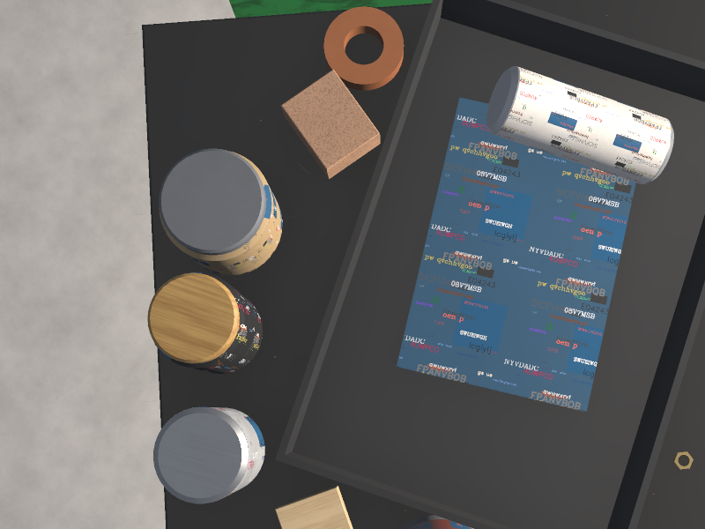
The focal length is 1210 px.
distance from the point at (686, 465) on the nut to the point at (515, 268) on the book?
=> 201 mm.
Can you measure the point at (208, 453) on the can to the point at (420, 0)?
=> 1158 mm.
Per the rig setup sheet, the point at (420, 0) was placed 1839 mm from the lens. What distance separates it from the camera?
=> 1839 mm.
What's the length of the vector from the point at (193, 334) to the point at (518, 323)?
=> 268 mm.
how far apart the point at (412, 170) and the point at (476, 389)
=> 181 mm.
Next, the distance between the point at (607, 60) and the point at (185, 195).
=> 351 mm.
